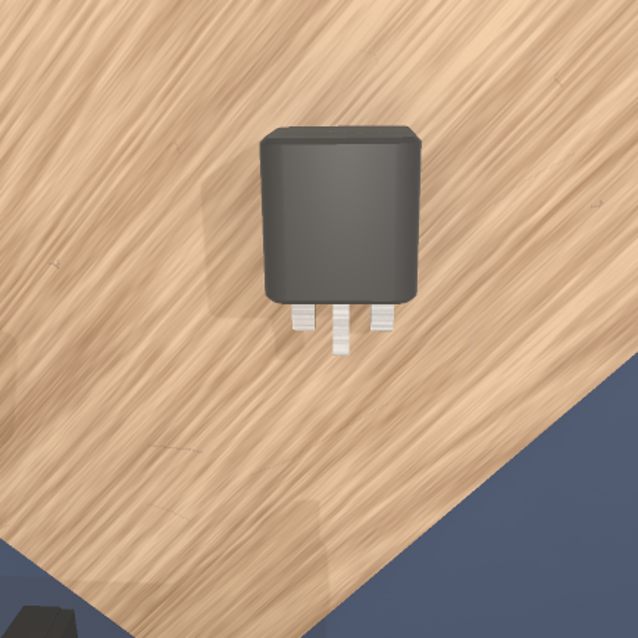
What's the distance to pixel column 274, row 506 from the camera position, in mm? approximately 240 mm
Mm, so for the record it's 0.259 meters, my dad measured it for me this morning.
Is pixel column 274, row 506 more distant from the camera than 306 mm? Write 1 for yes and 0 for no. 0
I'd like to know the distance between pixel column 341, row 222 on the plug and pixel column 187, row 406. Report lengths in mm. approximately 99 mm
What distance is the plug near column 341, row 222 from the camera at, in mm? approximately 182 mm
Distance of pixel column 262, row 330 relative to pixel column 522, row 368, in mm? approximately 85 mm
